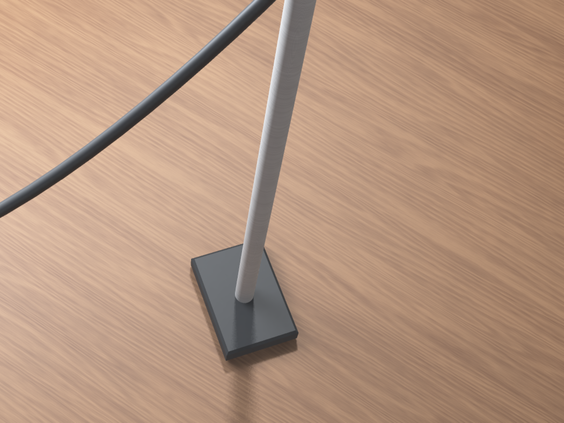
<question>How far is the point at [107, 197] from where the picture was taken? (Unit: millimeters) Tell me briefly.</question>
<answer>795 millimetres or so.</answer>
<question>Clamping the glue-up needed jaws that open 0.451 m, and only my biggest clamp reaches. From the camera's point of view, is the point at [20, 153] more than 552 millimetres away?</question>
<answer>Yes</answer>
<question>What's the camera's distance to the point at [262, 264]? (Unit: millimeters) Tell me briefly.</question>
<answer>The camera is 766 millimetres from the point at [262, 264].</answer>
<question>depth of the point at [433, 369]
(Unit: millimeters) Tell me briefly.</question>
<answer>The depth is 759 millimetres.</answer>
